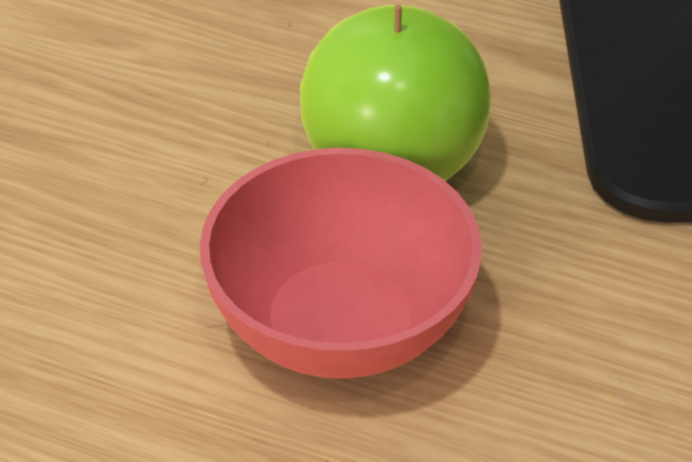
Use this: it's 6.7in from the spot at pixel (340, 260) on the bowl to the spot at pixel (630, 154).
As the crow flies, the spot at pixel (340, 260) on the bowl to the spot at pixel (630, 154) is 6.7in.
